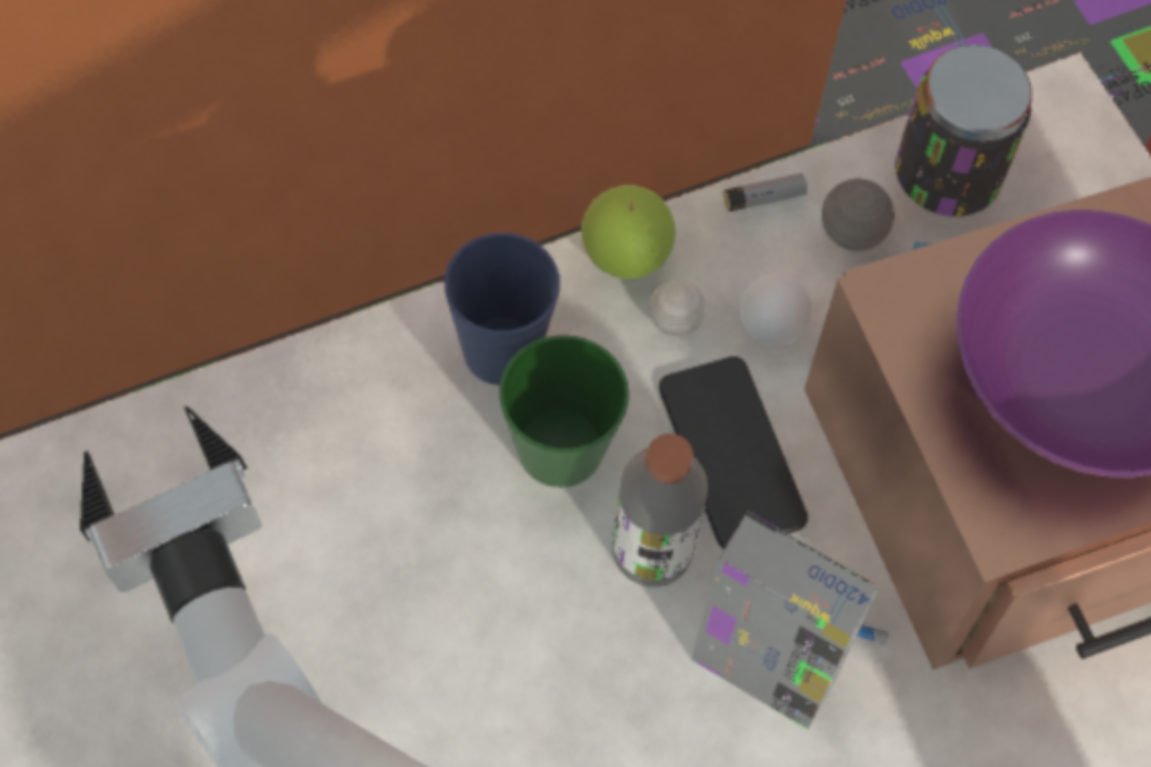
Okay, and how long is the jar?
0.14 m
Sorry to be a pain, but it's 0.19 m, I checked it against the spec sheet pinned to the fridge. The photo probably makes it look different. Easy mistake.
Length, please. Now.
0.19 m
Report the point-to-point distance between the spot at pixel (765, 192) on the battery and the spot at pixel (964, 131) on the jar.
0.24 m
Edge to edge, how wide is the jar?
0.12 m
